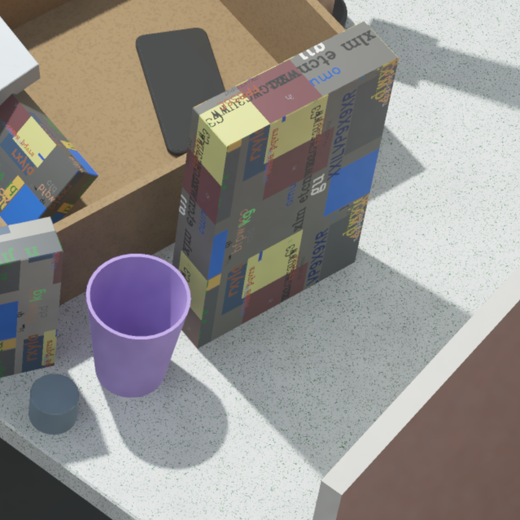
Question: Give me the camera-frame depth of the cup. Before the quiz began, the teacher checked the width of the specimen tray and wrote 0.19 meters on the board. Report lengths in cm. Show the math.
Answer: Physical size ≈ 8.3 cm
Edge pixels: (87, 308), (177, 340)
Apparent size = √((177 - 87)² + (340 - 308)²) = 96 px
Focal length ≈ 2920 px
Depth = focal length × physical size / apparent size = 2920 × 8.3 / 96 = 252.5 cm
